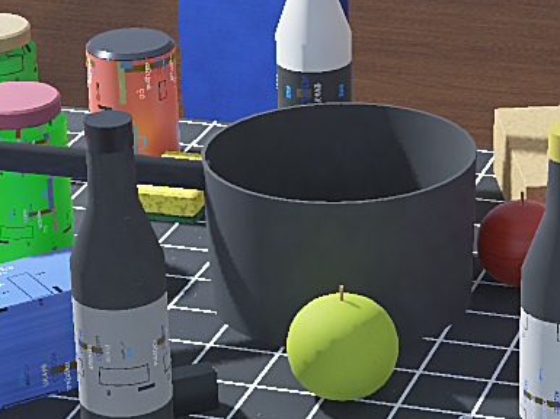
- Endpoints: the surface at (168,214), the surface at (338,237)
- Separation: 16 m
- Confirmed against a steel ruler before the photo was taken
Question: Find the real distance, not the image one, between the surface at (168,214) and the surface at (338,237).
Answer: About 0.29 m, going by the photo. Is 16 m a typo?

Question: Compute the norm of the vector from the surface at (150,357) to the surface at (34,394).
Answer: 0.15 m

